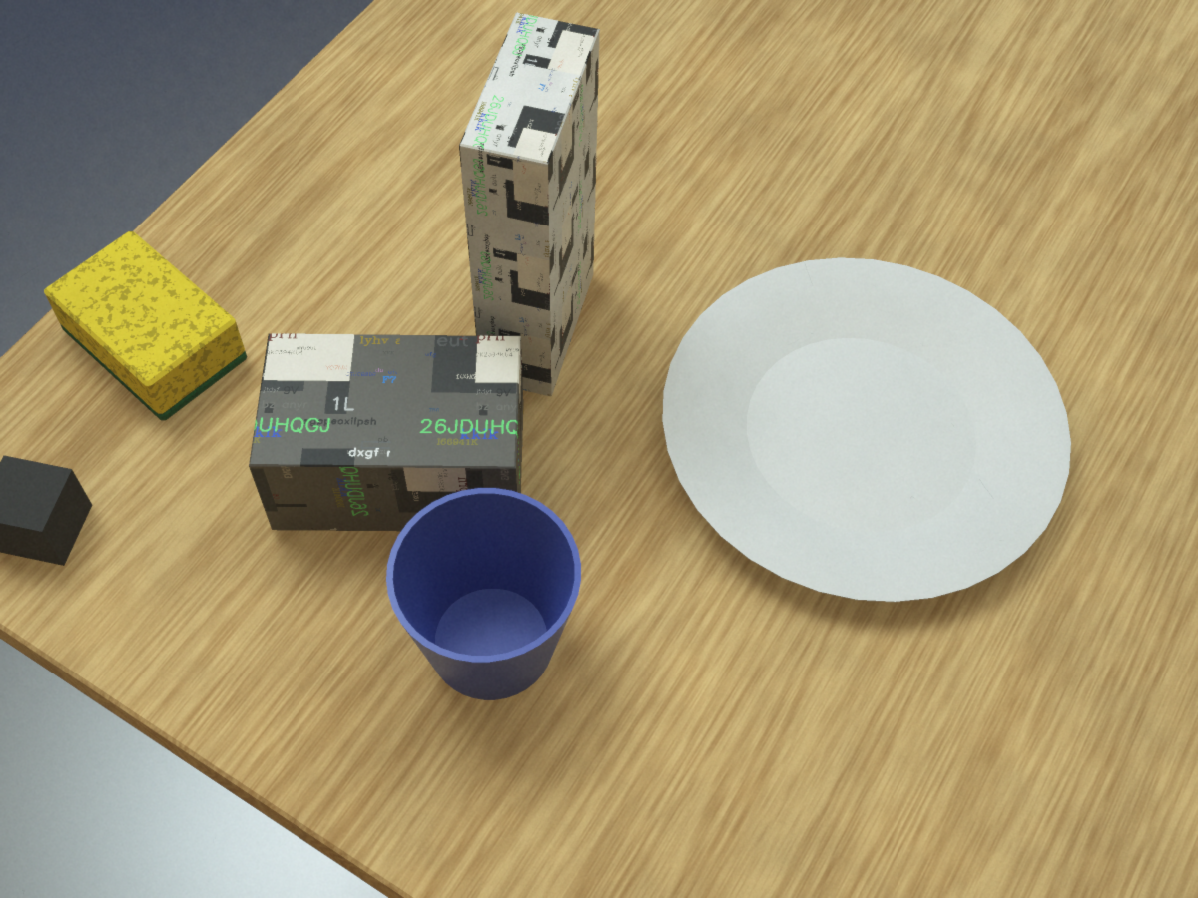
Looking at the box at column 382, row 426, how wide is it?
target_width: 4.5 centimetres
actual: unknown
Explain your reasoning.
Distance ≈ 70.9 cm
Edge pixels: (254, 431), (522, 434)
Size in the image = √((522 − 254)² + (434 − 431)²) = 268 px
Focal length ≈ 1430 px
Real size = distance × size in the image / focal length = 70.9 × 268 / 1430 = 13.3 cm
